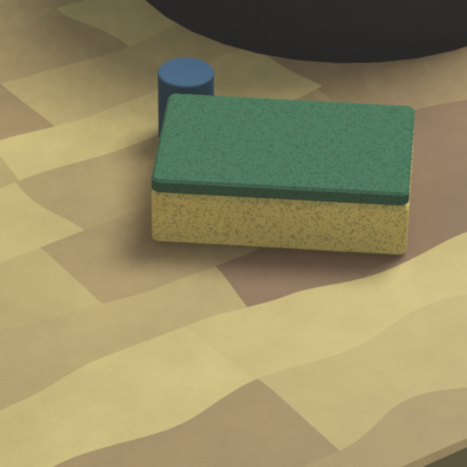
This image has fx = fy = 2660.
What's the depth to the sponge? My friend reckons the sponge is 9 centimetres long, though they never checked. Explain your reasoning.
True span ≈ 9.5 cm
Opposite edges: (153, 166), (411, 181)
Apparent span = √((411 - 153)² + (181 - 166)²) = 258 px
Depth = focal length · true span / apparent span = 2660 · 9.5 / 258 = 97.9 cm
